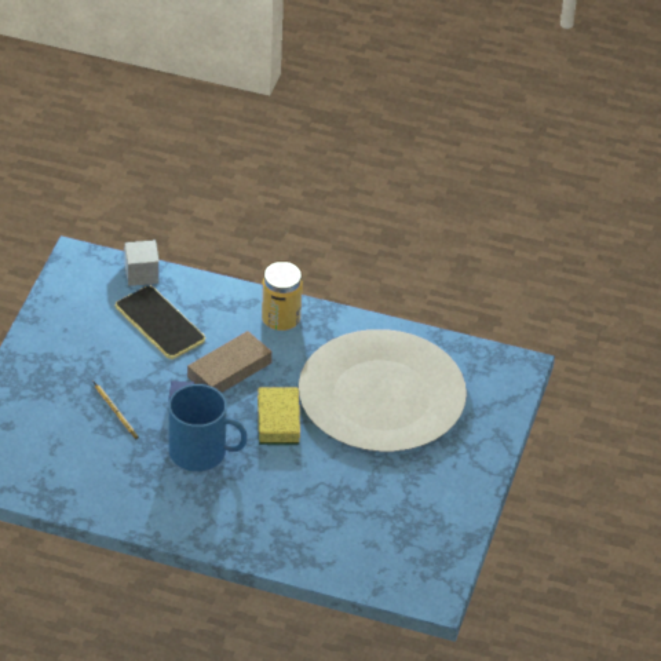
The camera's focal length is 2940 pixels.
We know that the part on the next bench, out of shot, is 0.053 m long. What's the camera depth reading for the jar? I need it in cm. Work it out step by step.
Physical span ≈ 11.0 cm
Edge pixels: (280, 330), (283, 263)
Span in the image = √((283 − 280)² + (330 − 263)²) = 67 px
Depth = focal length × physical span ÷ span in the image = 2940 × 11.0 ÷ 67 = 482.7 cm
